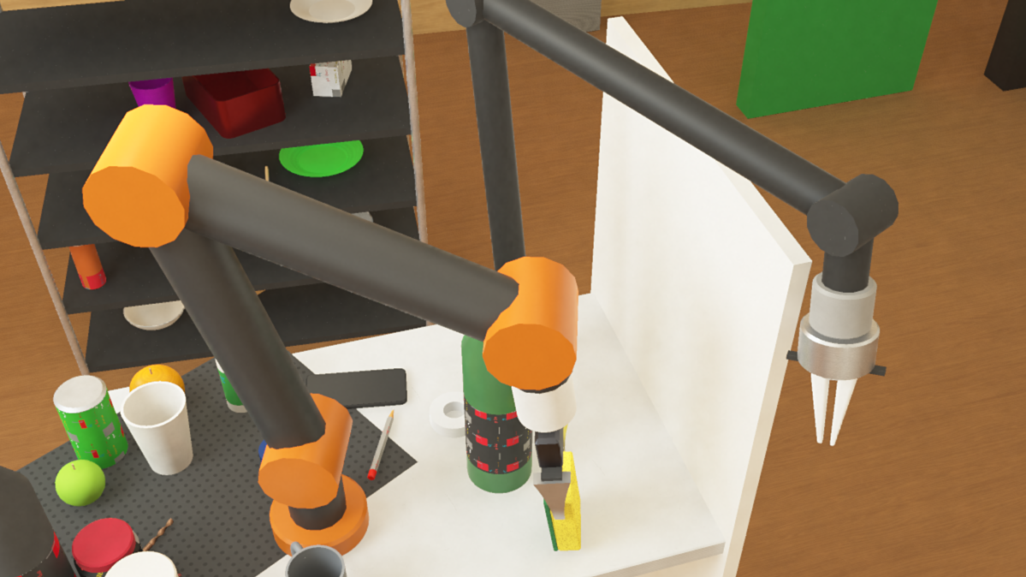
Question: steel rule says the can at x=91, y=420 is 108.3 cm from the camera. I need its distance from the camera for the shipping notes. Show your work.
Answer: Depth = 108.3 cm (from the question)
There's nothing to calculate: the depth is 108.3 cm.
